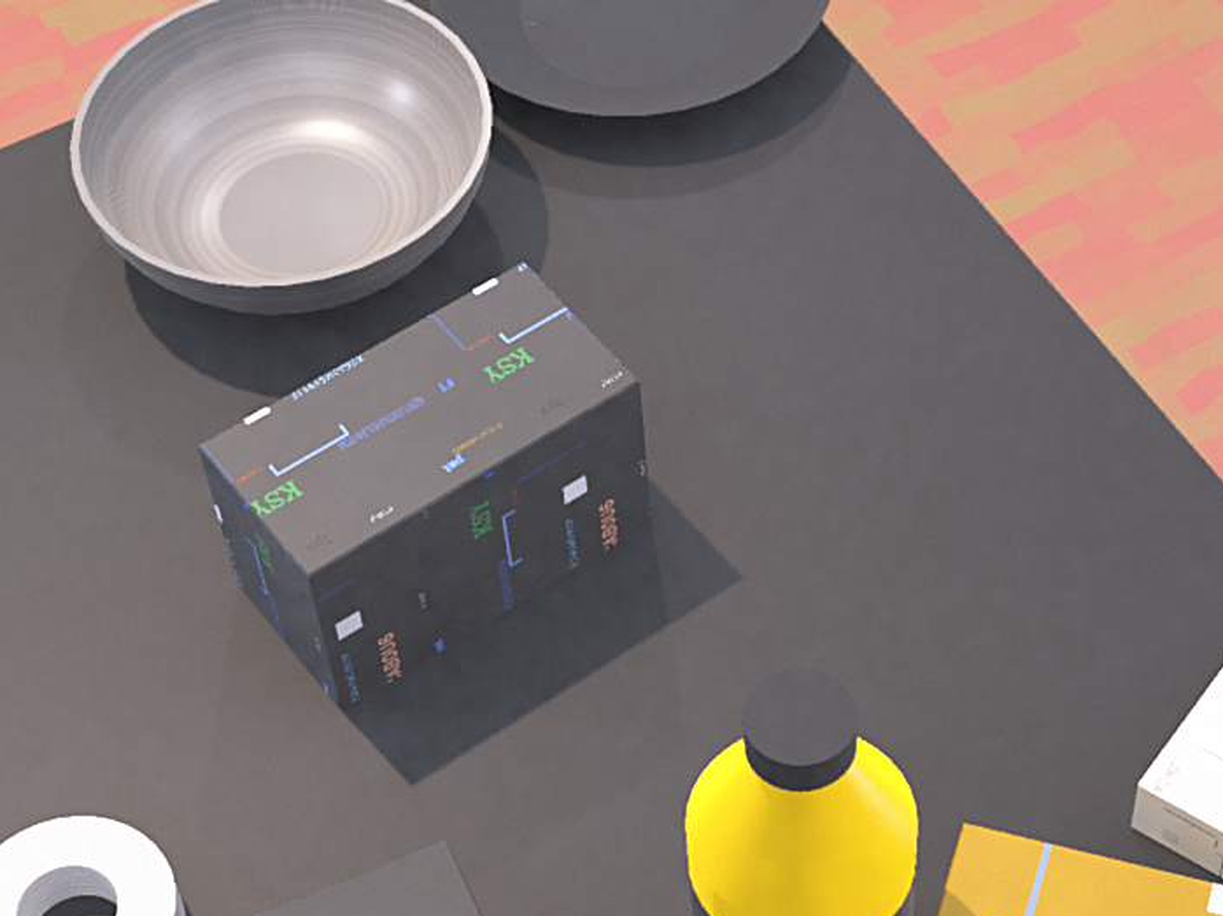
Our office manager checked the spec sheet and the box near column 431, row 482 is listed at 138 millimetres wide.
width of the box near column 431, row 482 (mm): 138
